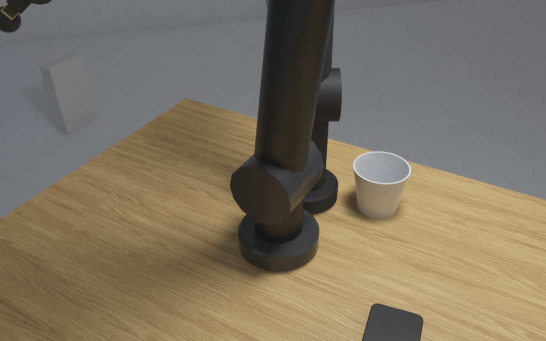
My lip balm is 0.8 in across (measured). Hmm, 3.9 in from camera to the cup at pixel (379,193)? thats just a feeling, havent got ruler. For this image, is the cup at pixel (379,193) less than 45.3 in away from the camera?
yes

